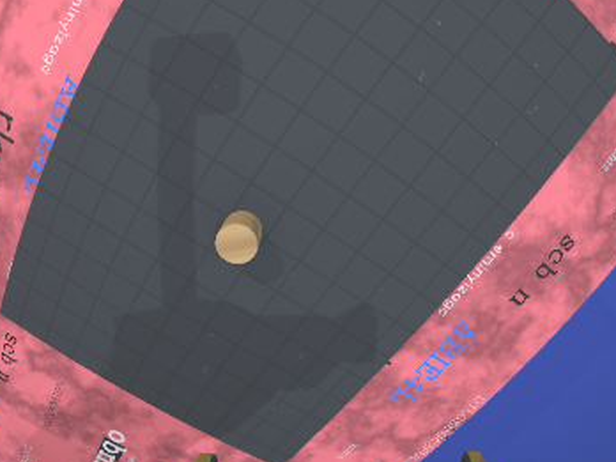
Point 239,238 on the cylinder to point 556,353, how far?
145.6 centimetres
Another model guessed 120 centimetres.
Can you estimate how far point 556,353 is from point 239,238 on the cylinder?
145.6 centimetres
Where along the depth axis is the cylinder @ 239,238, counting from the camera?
22.4 centimetres
